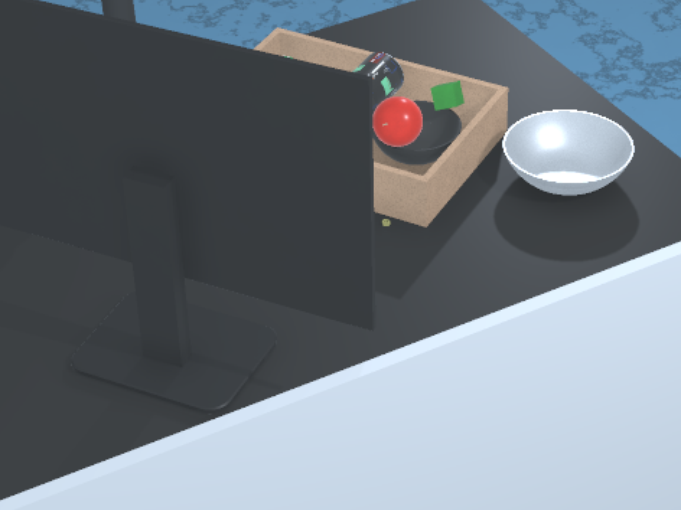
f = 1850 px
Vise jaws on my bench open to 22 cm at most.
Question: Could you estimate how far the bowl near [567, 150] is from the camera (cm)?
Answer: 262 cm

